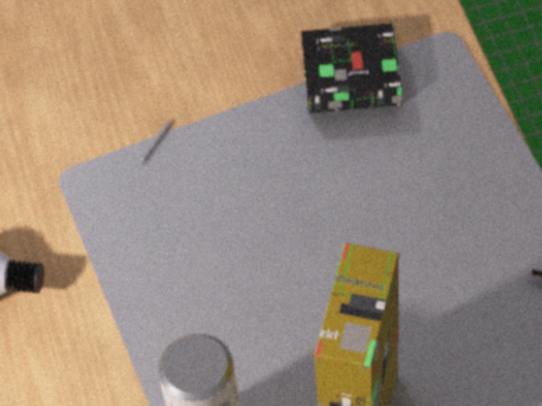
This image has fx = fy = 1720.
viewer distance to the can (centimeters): 120
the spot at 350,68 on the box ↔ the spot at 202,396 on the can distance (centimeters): 39
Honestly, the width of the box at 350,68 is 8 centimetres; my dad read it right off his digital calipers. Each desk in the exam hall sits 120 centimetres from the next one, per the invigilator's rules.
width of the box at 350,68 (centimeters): 8
